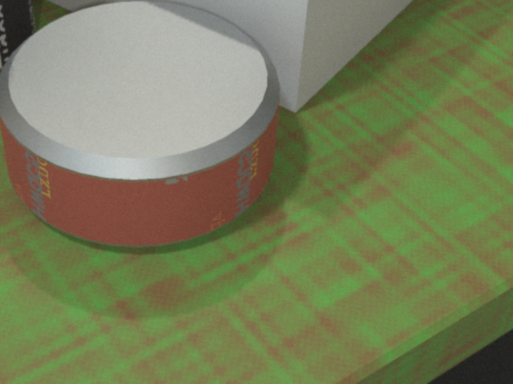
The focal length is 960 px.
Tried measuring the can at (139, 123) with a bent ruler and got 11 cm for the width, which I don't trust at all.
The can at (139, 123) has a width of 8 cm.
